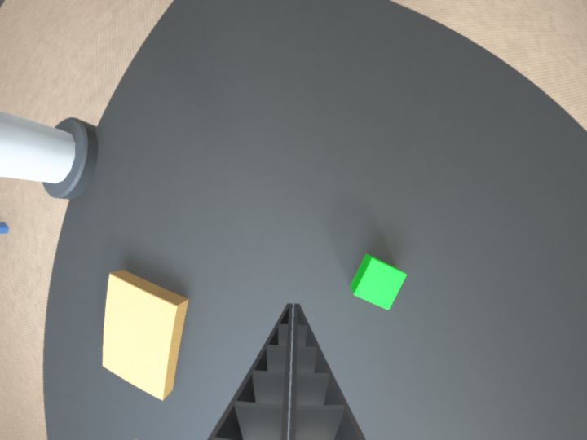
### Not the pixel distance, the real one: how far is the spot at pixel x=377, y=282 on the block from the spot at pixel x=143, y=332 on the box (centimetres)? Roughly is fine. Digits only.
20

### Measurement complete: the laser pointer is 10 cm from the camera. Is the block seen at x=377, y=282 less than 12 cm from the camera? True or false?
False.

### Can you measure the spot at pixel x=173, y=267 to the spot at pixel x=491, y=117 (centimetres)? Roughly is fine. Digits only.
32

